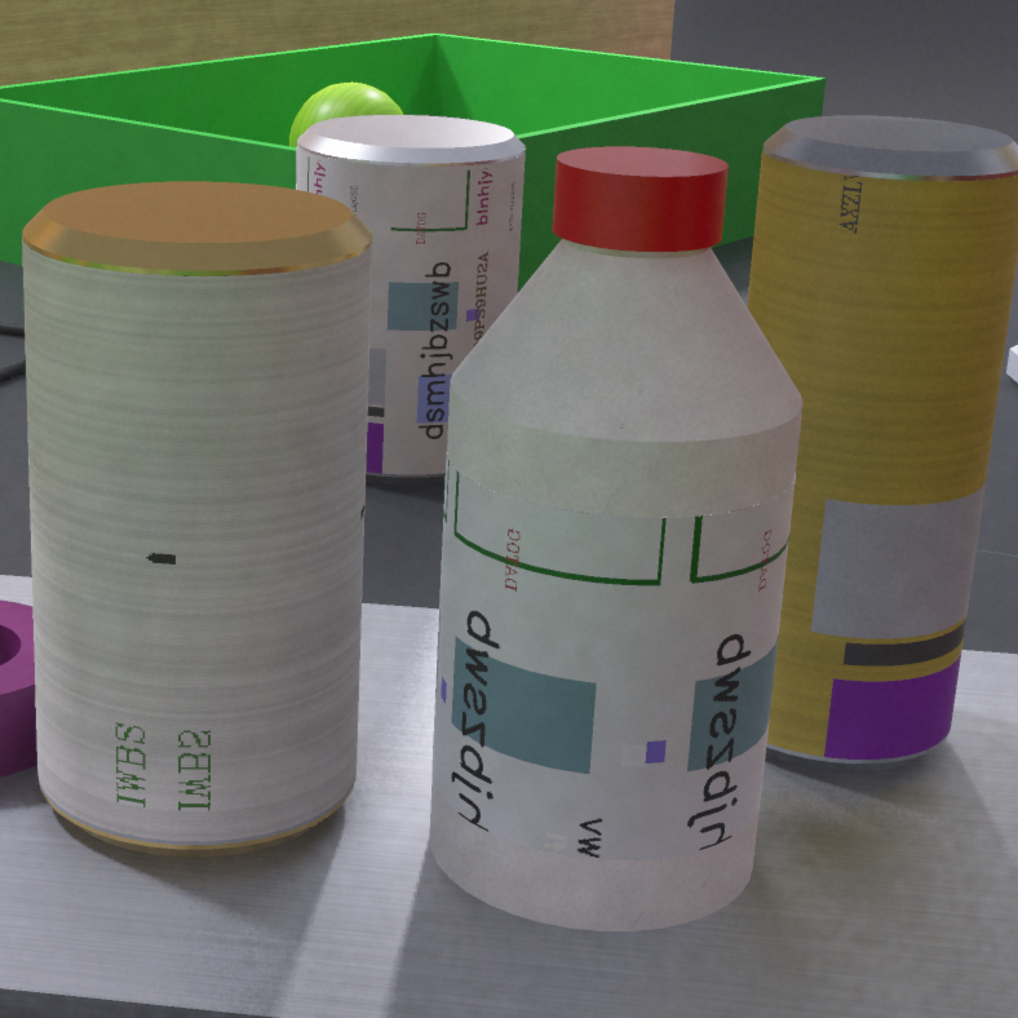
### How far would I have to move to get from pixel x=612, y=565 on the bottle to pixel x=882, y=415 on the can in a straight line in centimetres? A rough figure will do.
9 centimeters

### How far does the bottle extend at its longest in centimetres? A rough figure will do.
14 centimeters

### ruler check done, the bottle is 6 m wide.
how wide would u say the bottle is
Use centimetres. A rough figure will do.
That 6 m doesn't fit this picture. I'd estimate 6 centimeters.

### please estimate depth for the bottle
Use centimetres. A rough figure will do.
34 centimeters

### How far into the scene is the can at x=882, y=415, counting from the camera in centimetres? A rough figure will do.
40 centimeters

